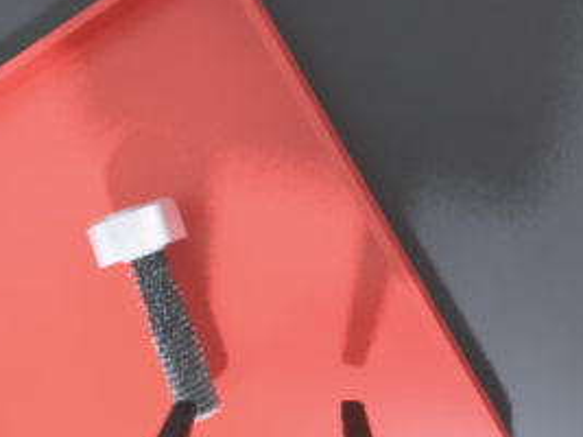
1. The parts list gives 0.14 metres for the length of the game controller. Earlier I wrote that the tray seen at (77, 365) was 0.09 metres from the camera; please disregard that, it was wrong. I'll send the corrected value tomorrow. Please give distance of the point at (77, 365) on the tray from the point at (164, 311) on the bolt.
roughly 0.041 metres
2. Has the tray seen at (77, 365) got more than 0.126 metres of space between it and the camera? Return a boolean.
true
